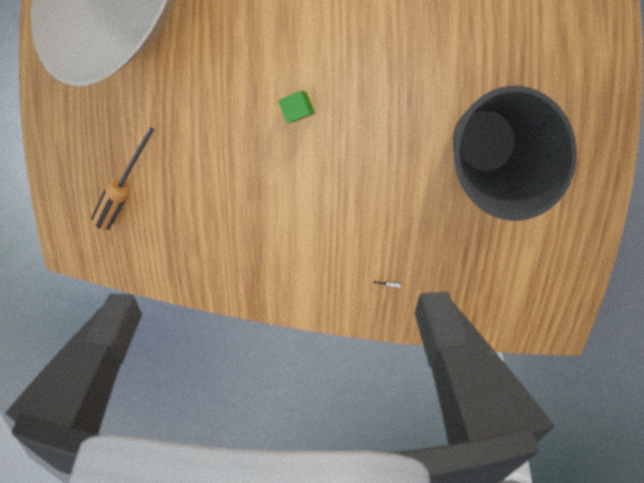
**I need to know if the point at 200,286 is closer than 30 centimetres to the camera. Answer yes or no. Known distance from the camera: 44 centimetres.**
No.

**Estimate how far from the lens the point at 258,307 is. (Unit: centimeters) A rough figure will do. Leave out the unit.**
43

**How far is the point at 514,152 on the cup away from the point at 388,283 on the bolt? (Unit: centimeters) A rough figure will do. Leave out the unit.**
18

